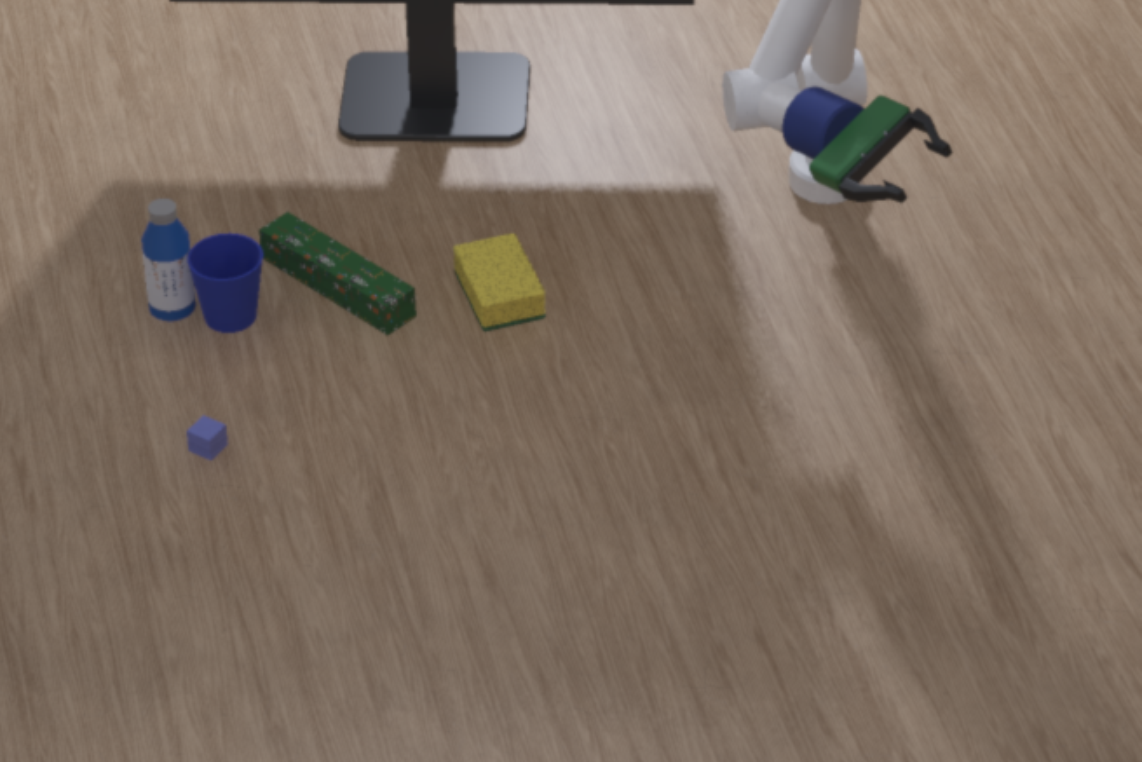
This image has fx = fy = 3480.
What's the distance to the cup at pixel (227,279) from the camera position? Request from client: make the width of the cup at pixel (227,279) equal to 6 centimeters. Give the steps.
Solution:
Physical size ≈ 6.9 cm
Endpoints: (194, 283), (258, 283)
Apparent size = 258 − 194 = 64 px
Depth = focal length × physical size / apparent size = 3480 × 6.9 / 64 = 375.2 cm
